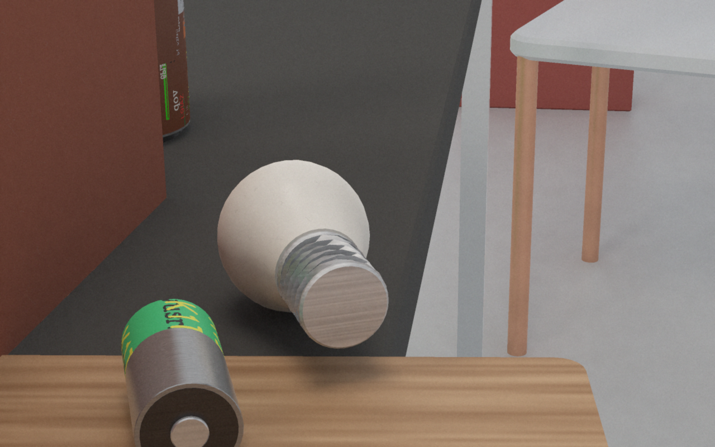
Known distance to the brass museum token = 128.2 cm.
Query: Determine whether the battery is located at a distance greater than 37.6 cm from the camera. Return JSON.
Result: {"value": false}
